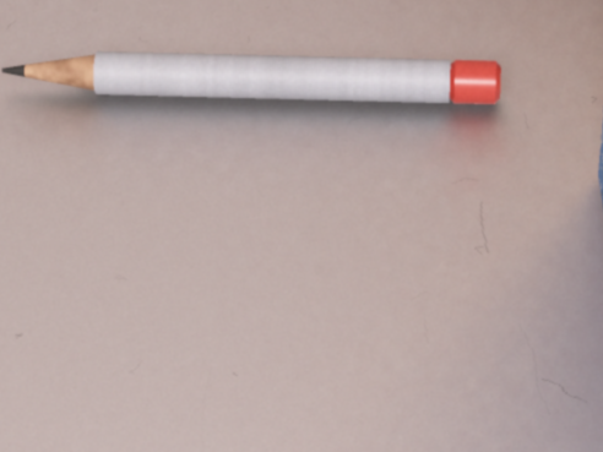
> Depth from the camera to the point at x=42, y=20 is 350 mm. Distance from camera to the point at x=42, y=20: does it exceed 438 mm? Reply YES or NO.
NO
